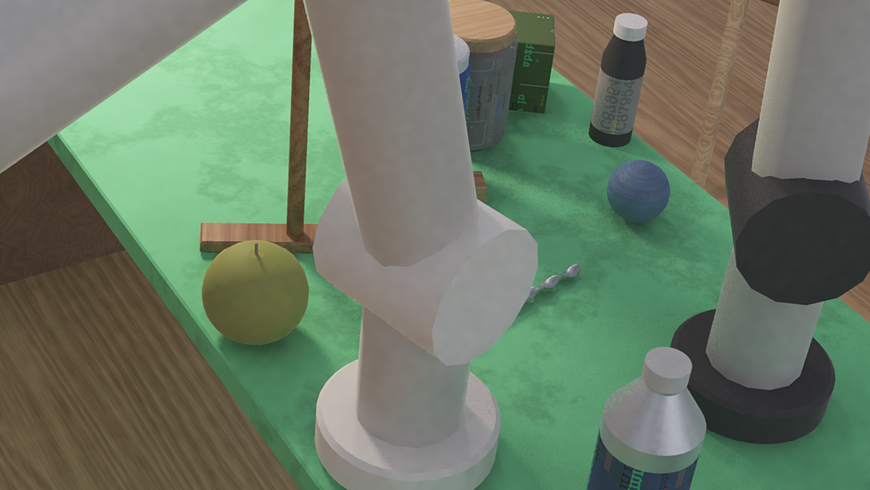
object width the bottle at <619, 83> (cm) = 4
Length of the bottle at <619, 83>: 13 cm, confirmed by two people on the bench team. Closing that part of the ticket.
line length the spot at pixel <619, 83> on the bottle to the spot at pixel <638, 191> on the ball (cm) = 14
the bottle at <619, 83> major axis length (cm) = 13
